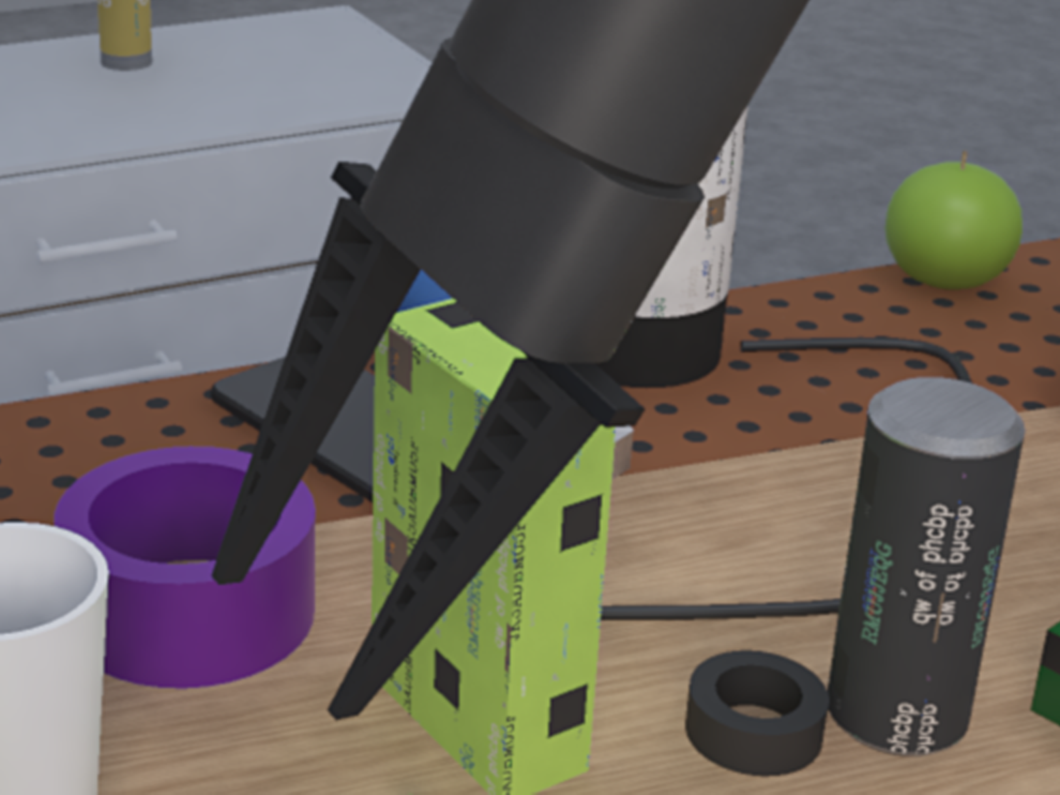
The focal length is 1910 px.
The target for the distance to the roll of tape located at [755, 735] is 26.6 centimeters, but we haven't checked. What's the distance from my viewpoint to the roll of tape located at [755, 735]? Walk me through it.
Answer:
Physical size: about 5.0 cm
Edges: (686, 705), (824, 720)
Size in pixels = sqrt((824 - 686)^2 + (720 - 705)^2) = 139 px
Distance = focal length * physical size / size in pixels = 1910 * 5.0 / 139 = 68.7 cm
